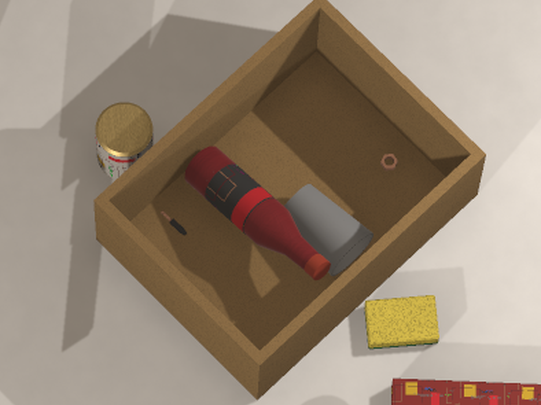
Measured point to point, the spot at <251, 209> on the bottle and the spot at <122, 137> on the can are 0.19 metres apart.
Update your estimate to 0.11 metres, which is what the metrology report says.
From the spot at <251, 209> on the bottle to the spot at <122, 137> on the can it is 0.11 metres.
